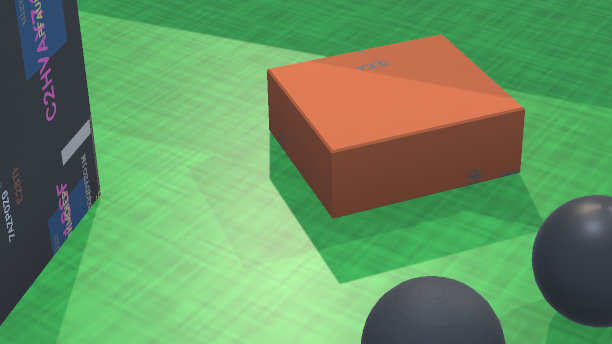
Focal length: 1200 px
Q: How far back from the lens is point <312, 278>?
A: approx. 16.6 inches
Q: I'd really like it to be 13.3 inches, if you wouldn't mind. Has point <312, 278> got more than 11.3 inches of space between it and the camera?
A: yes
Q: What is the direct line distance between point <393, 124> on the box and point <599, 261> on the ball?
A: approx. 4.2 inches
